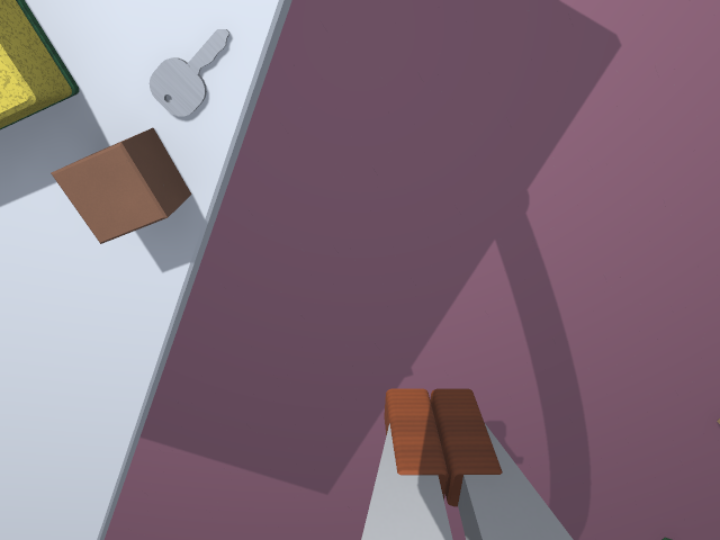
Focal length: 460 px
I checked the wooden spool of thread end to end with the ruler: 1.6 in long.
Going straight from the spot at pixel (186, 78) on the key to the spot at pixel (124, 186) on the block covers 2.5 in.
